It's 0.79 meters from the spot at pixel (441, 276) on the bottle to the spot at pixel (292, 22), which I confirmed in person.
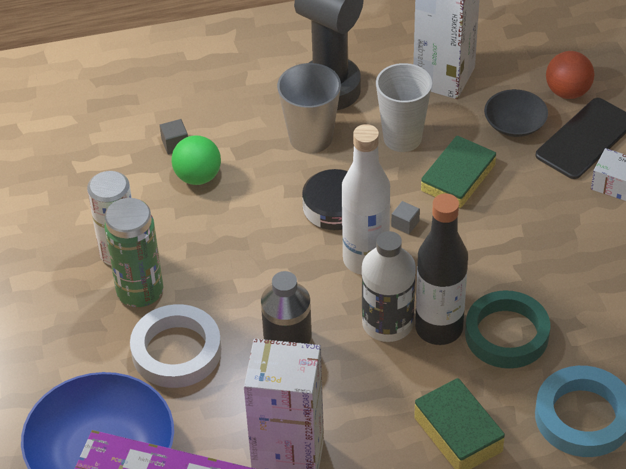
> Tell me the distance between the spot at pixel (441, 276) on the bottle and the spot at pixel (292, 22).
0.79 meters
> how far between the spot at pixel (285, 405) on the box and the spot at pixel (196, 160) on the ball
Roughly 0.61 meters
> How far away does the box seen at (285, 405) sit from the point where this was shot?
Roughly 2.26 meters
